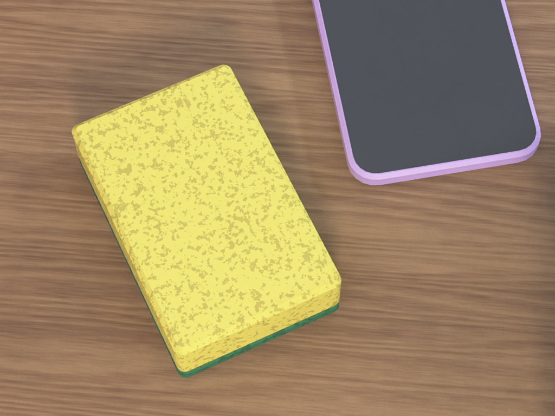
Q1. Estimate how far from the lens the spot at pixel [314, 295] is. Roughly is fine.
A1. 55 cm

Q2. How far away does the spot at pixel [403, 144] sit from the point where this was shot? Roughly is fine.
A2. 59 cm

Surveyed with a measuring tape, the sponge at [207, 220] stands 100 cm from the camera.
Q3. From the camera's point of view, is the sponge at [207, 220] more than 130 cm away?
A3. no

